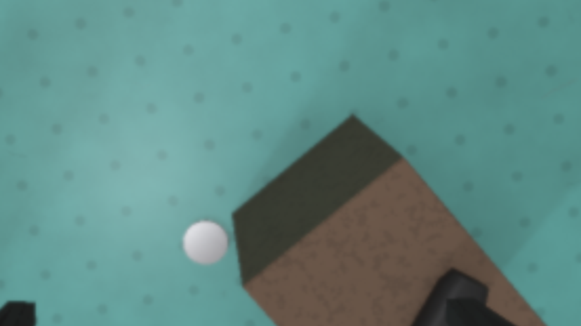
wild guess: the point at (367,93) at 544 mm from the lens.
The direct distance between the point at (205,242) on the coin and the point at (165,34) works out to 104 mm.
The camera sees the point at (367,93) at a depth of 389 mm.
